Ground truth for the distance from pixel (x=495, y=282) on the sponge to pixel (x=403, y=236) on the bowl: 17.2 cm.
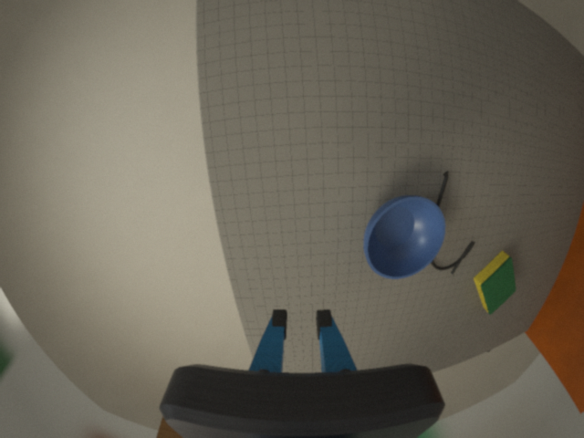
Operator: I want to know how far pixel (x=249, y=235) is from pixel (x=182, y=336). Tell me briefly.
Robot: Straight line: 128.1 cm.
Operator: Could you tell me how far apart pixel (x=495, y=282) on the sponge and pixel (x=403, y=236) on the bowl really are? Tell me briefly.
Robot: It comes to 17.2 cm.
